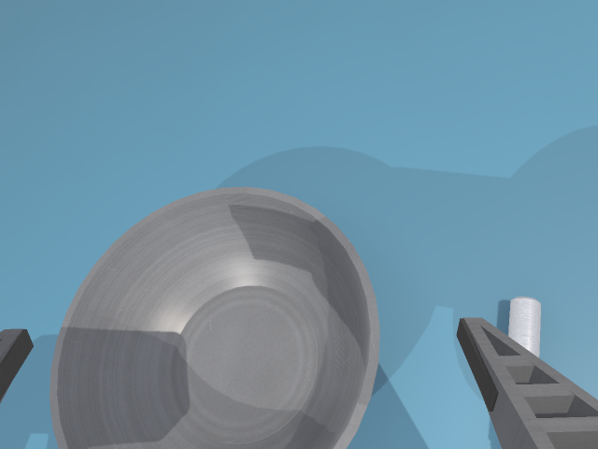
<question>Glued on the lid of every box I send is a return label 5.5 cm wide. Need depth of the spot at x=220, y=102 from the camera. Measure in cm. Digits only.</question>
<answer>27.7</answer>
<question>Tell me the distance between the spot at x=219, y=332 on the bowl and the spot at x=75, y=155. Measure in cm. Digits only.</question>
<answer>15.7</answer>
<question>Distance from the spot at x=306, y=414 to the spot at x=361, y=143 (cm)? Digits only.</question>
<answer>13</answer>
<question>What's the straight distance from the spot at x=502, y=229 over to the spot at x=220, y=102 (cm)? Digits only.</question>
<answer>17</answer>
